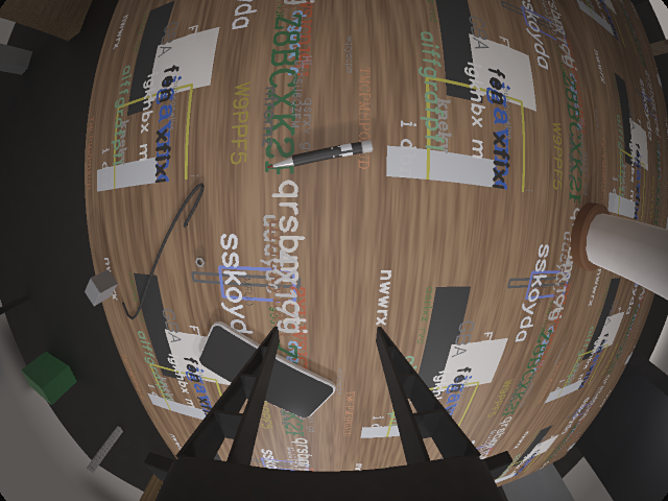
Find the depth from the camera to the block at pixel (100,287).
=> 22.1 cm
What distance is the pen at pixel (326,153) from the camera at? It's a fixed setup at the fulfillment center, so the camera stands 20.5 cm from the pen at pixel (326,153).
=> 20.5 cm
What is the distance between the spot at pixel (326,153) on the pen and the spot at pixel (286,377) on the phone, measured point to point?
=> 23.7 cm
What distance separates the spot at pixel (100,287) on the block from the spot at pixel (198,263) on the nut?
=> 15.3 cm
